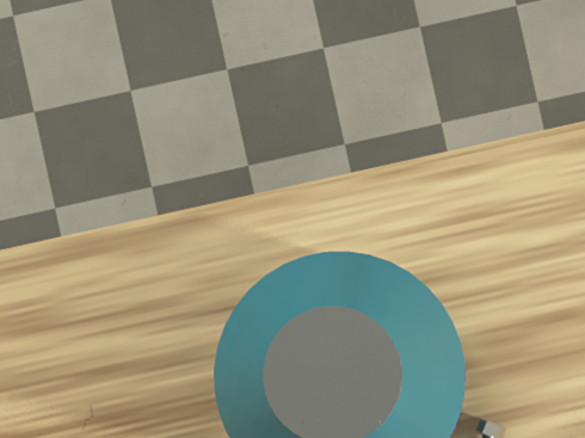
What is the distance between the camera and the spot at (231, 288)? 97.3 cm
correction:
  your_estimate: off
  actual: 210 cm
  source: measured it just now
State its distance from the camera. 210 cm
